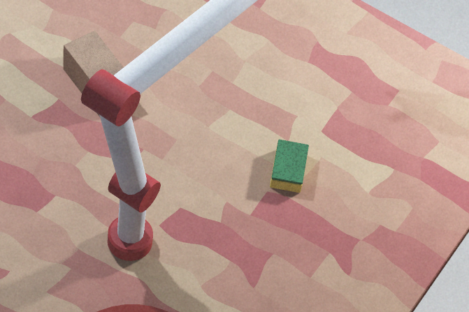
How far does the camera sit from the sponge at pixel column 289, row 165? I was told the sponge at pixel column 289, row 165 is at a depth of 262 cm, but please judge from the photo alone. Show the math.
Real span ≈ 9.3 cm
Endpoints: (285, 190), (293, 142)
Apparent span = √((293 - 285)² + (190 - 142)²) = 49 px
Focal length ≈ 1690 px
Depth = focal length · real span / apparent span = 1690 · 9.3 / 49 = 320.8 cm
